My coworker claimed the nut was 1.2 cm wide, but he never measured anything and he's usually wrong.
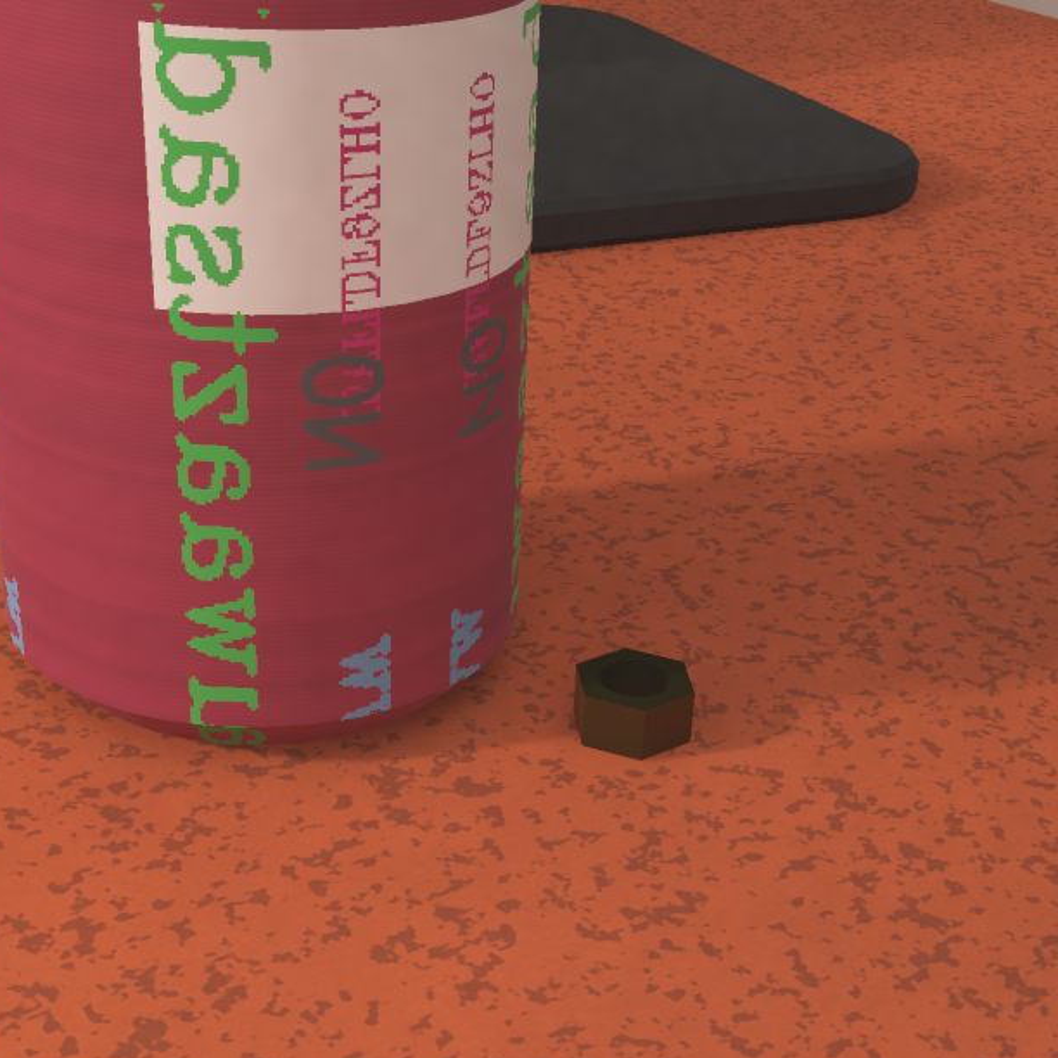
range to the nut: 22.7 cm
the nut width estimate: 1.3 cm
